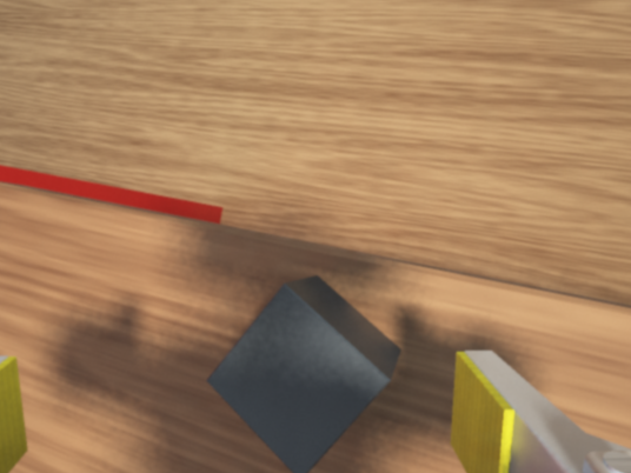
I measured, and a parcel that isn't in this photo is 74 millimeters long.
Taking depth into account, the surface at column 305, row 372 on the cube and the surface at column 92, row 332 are 115 millimeters apart.
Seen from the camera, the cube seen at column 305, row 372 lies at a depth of 126 millimeters.
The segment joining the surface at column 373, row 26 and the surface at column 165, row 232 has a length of 958 millimeters.
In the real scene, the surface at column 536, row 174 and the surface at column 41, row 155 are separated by 1270 millimeters, point to point.
